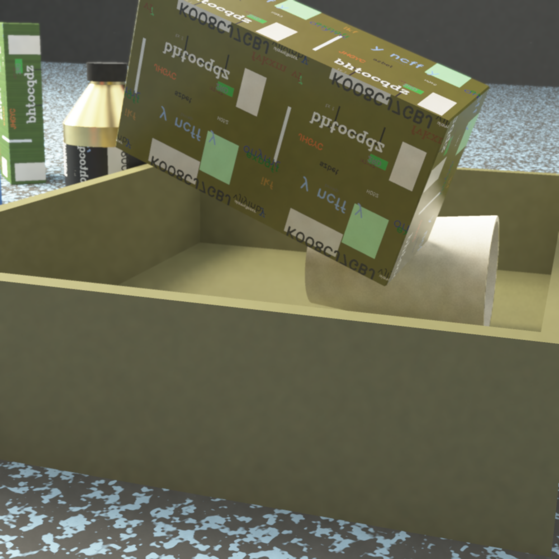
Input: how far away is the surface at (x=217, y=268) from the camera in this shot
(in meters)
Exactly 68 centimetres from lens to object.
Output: 0.68
